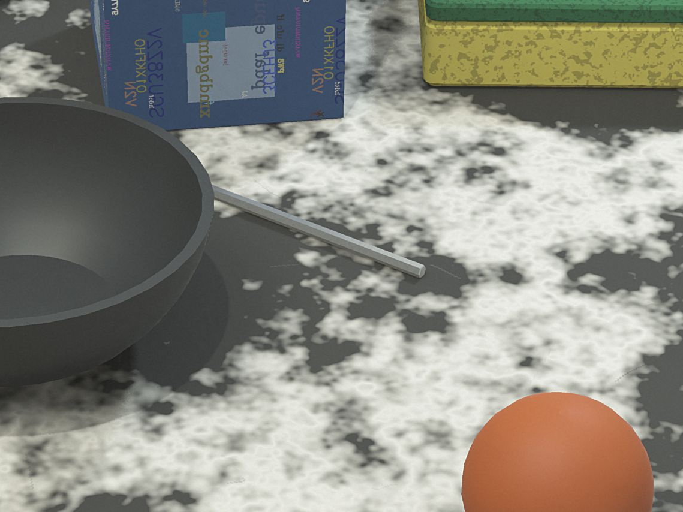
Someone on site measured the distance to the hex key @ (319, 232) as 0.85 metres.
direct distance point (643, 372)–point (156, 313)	0.16 metres
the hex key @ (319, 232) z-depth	0.85 metres
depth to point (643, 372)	0.79 metres
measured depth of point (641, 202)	0.87 metres
